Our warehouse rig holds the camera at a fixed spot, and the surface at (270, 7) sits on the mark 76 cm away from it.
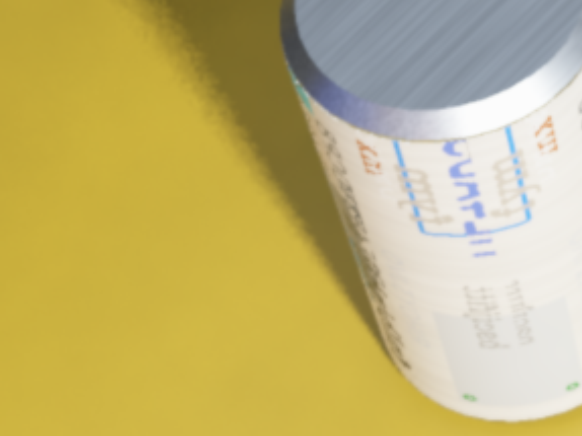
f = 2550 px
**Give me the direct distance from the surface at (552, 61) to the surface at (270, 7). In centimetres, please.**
21.6 cm.

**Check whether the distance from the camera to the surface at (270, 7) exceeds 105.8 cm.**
No.

